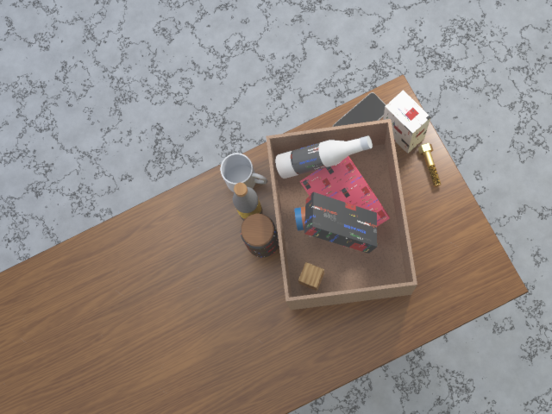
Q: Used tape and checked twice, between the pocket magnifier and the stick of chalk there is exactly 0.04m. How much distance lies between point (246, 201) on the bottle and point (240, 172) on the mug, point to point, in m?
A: 0.21
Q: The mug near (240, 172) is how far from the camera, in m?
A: 2.16
